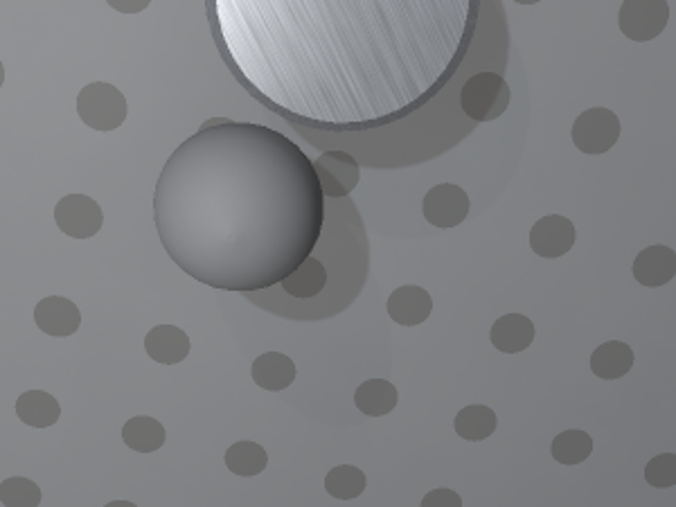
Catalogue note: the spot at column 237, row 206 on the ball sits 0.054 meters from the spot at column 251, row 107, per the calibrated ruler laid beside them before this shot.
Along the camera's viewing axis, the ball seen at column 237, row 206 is 0.275 meters out.
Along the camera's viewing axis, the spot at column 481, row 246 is 0.336 meters out.
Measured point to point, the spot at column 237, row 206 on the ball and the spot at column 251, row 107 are 0.054 meters apart.
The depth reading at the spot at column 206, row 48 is 0.309 meters.
